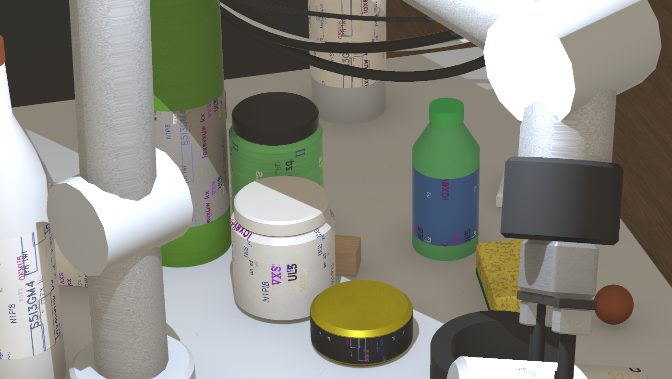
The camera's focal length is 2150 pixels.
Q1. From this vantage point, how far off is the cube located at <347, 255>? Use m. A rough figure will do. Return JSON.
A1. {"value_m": 1.9}

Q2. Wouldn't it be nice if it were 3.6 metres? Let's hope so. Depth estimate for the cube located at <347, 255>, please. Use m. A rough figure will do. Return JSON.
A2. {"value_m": 1.9}

